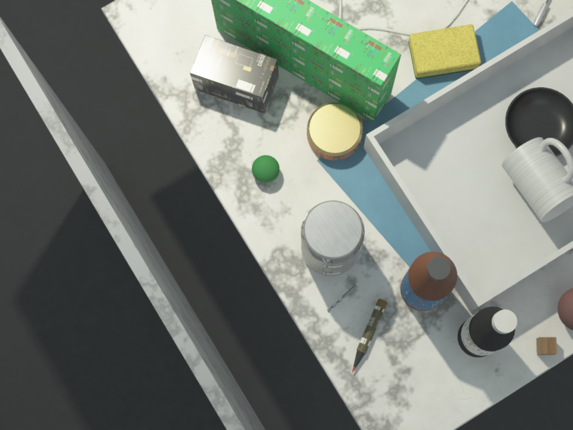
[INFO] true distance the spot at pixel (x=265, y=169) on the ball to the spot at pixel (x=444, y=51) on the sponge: 1 ft
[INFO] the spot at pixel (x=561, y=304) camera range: 5 ft
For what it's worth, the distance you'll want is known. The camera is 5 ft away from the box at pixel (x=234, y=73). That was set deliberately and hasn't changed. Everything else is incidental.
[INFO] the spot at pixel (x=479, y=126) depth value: 5 ft
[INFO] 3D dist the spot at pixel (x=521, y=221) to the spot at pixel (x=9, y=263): 4 ft
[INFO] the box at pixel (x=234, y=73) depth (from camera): 5 ft
